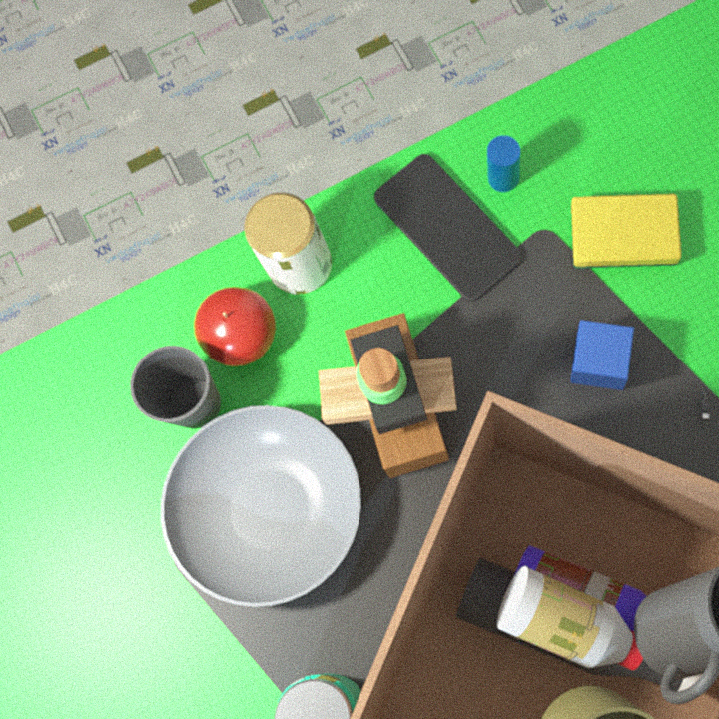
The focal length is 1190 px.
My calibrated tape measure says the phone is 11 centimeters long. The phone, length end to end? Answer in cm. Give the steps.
True span ~ 11.0 cm (given)
So the length is 11.0 cm.
